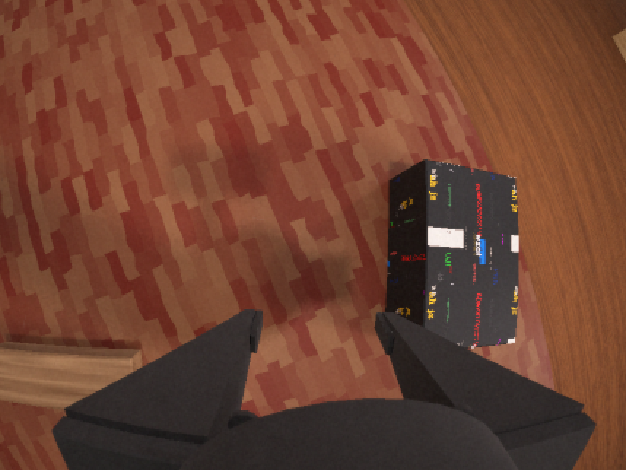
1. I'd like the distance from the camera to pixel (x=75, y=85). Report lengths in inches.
Approx. 7.8 inches.
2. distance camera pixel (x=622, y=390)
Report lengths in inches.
Approx. 48.5 inches.
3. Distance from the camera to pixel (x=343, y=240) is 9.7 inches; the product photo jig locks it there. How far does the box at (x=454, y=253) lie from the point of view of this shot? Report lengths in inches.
Approx. 8.1 inches.
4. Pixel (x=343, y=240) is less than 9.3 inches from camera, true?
No.
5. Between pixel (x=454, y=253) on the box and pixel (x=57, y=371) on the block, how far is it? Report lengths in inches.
Approx. 10 inches.
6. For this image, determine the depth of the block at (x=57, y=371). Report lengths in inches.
Approx. 6.6 inches.
